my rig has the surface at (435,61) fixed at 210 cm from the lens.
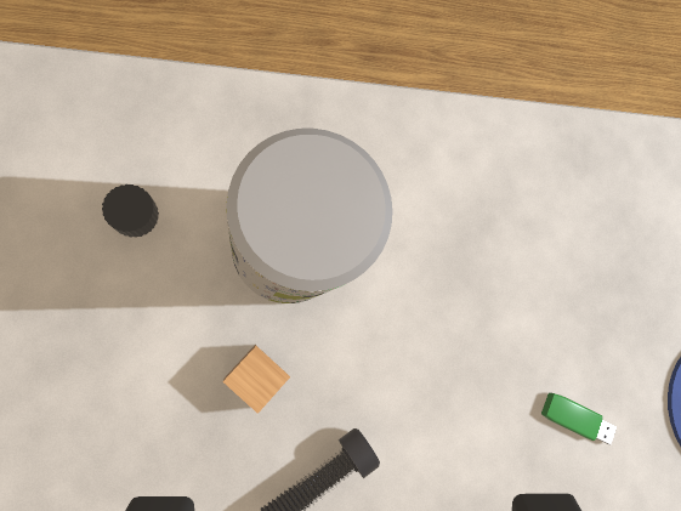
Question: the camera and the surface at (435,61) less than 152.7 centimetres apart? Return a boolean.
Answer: false

